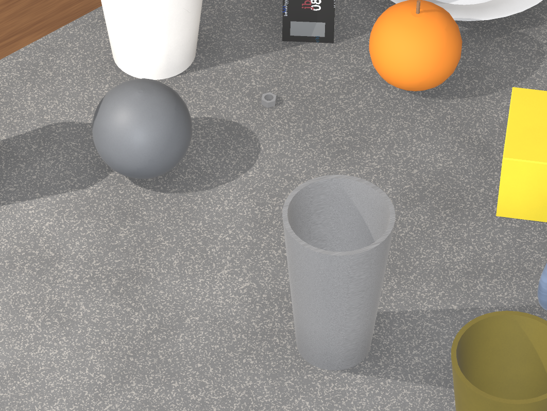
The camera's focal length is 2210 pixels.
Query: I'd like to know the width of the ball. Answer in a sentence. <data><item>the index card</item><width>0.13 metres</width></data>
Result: The span of the ball from edge to edge is 0.07 metres.
